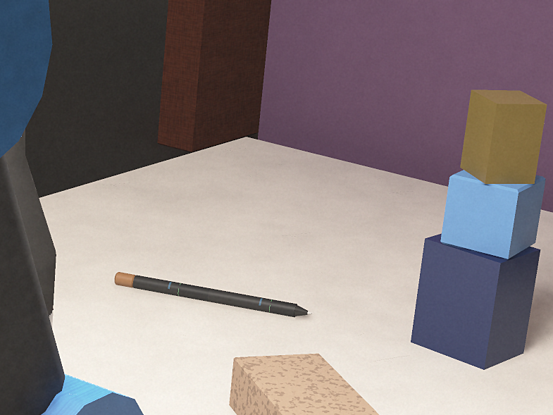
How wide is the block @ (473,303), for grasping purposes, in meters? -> About 0.067 m
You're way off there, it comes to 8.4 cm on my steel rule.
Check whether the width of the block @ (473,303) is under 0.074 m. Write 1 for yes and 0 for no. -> 0
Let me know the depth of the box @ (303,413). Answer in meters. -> About 0.98 m
